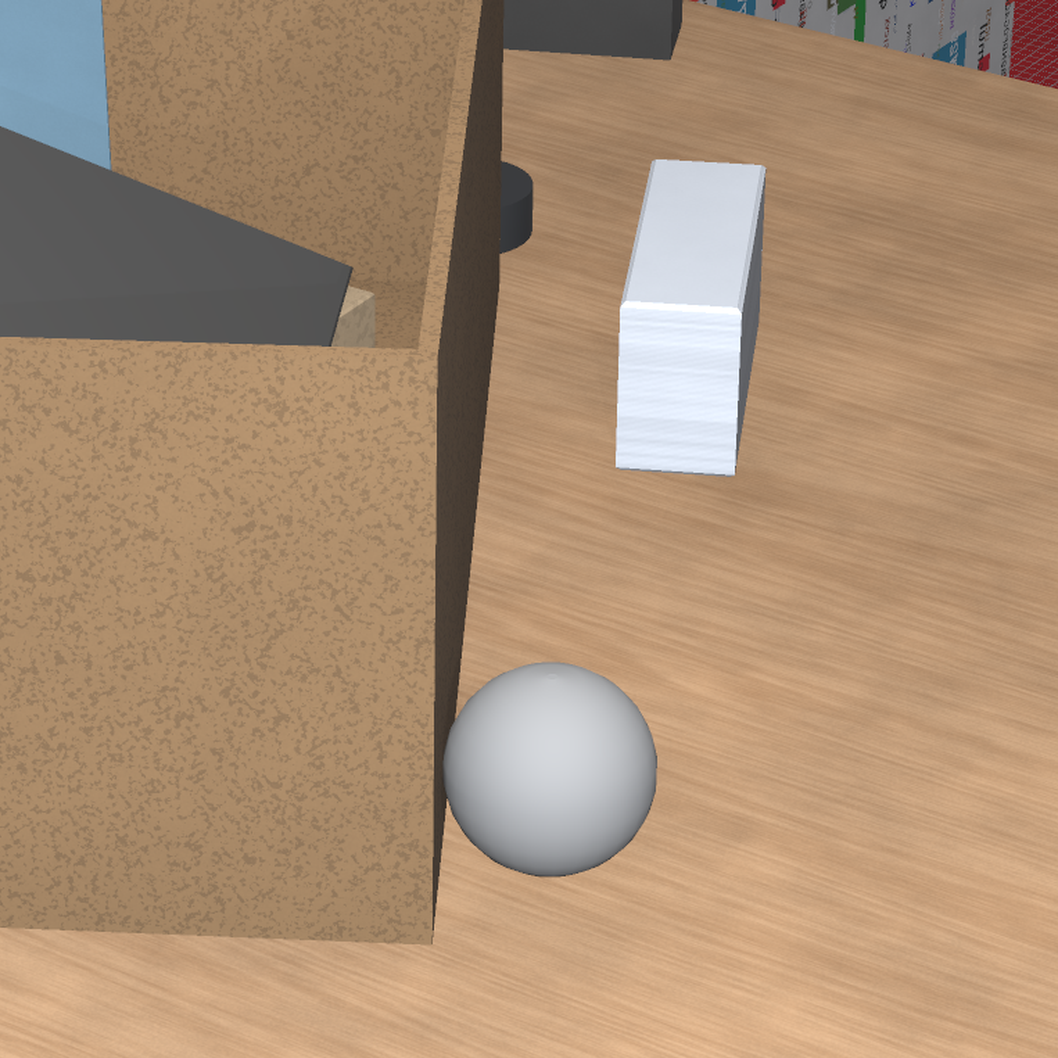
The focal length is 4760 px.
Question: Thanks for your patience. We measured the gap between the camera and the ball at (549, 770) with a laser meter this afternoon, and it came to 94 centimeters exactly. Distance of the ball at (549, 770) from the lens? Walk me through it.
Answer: Distance from the camera = 94.0 cm (as stated)
Answer: 94.0 cm
